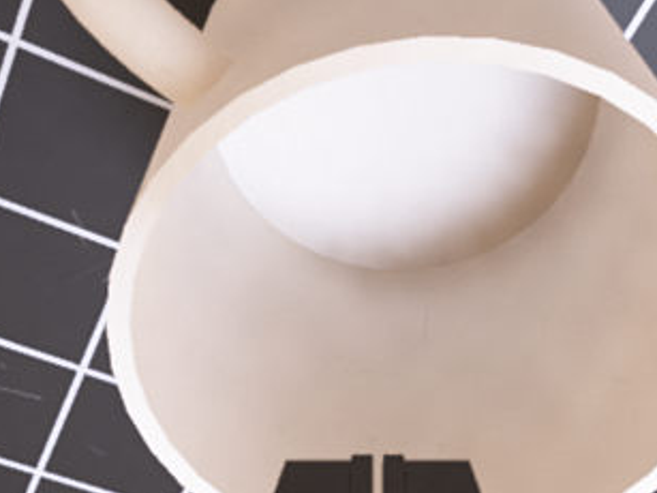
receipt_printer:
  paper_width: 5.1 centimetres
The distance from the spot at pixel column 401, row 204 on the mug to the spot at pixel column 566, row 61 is 11.2 centimetres.
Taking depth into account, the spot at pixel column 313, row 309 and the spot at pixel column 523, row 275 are 4.7 centimetres apart.
